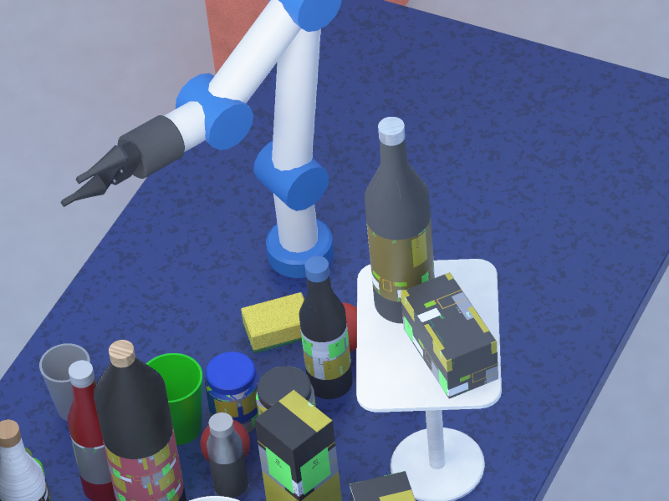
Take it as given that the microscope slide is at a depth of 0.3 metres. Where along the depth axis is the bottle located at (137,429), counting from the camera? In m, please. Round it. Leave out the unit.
3.3
